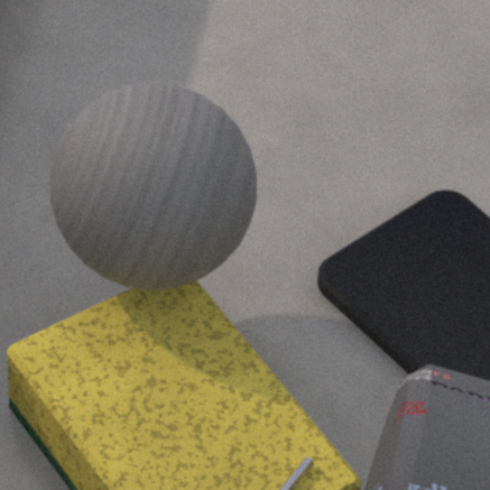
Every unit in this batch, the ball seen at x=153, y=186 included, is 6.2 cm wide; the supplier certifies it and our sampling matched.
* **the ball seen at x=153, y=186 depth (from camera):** 85.6 cm.
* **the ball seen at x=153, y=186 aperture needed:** 6.2 cm.
